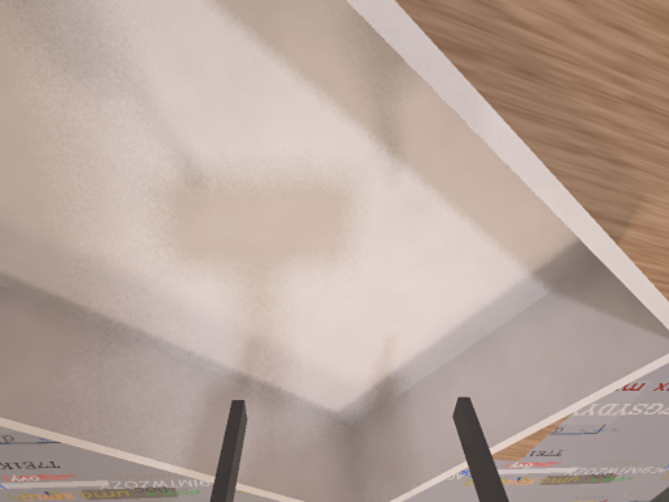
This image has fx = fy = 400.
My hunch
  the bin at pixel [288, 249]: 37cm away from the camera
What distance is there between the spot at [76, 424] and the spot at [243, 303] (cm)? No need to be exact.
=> 8cm
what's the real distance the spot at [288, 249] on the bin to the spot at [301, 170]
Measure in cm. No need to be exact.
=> 4cm
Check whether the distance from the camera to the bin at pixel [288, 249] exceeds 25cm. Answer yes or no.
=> No
